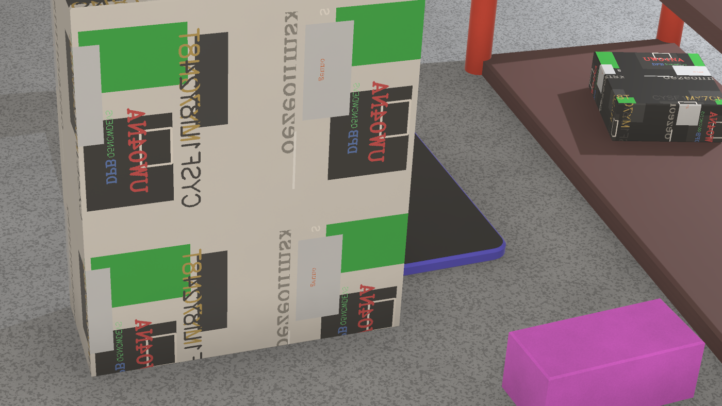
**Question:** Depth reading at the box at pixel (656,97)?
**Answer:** The depth is 957 millimetres.

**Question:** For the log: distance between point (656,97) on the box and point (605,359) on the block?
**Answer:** I get 293 millimetres.

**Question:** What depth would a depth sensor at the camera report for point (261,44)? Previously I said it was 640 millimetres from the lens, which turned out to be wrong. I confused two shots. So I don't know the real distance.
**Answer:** 674 millimetres or so.

